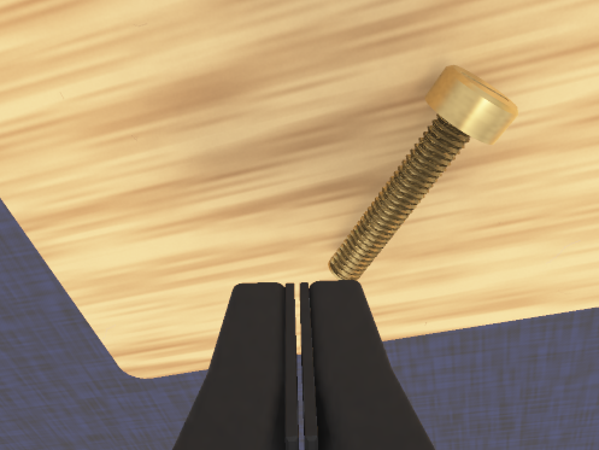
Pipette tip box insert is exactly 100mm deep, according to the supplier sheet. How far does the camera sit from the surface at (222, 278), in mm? approximately 181mm
